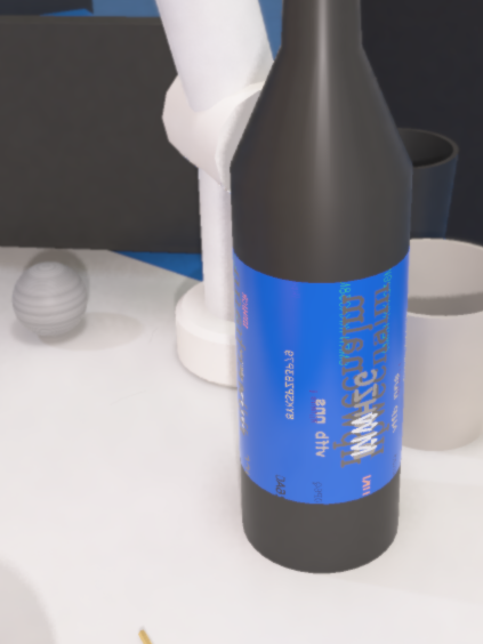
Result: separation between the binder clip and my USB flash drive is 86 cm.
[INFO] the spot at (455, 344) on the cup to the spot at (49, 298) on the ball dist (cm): 26.1
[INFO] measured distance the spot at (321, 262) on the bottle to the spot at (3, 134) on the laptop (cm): 36.7
